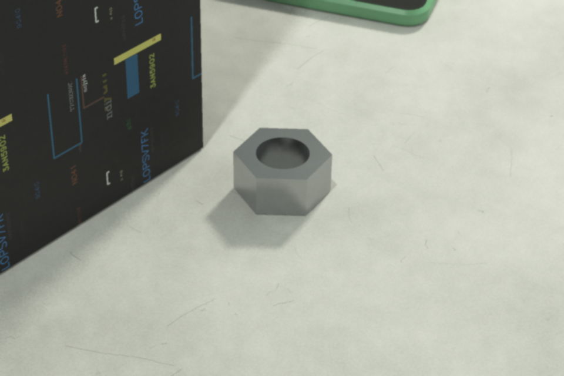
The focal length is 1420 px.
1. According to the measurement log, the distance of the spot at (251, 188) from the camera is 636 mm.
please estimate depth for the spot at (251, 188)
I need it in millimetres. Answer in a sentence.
Relative to the camera, the spot at (251, 188) sits at a depth of 636 millimetres.
